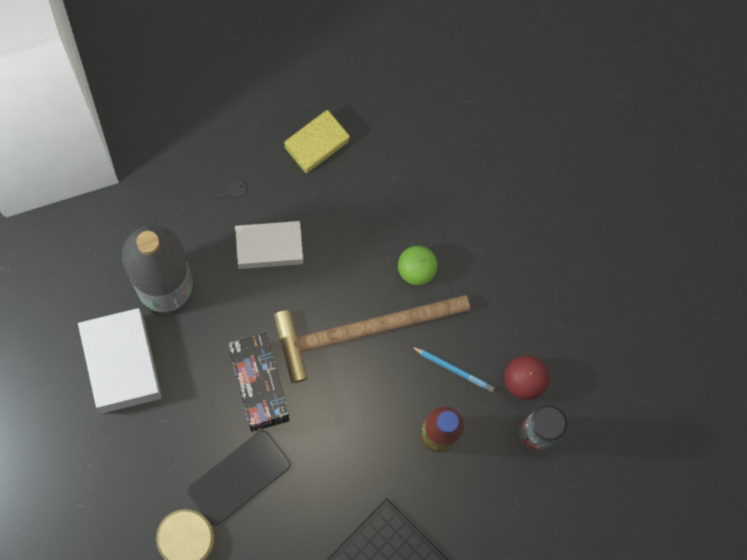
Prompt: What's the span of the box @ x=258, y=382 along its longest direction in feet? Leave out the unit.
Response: 0.4

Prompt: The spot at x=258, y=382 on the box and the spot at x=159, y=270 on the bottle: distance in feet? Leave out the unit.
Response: 0.9

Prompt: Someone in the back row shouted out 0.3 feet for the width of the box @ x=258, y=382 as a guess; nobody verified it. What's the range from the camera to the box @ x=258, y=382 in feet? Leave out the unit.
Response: 7.5

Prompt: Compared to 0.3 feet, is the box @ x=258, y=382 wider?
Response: no

